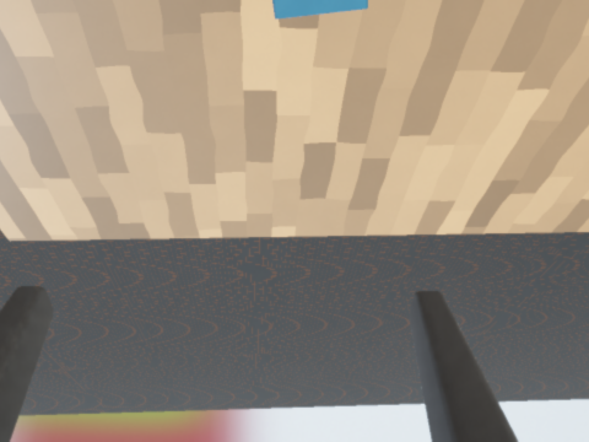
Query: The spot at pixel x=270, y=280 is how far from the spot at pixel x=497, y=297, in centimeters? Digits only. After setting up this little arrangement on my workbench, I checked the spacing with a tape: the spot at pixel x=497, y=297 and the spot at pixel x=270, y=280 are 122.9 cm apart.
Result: 122.9
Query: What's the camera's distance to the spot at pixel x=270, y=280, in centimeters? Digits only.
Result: 271.3
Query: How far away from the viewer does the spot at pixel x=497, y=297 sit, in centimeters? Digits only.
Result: 302.9
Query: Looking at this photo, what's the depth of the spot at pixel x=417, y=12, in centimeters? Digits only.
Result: 33.2
